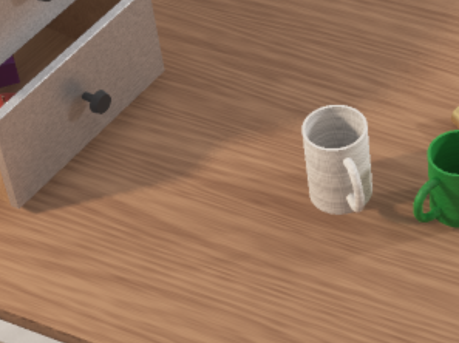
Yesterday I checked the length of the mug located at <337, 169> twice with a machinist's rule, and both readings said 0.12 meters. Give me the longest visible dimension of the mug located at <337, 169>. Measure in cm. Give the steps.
Physical size: about 12.0 cm (from the question)
So the length is 12.0 cm.
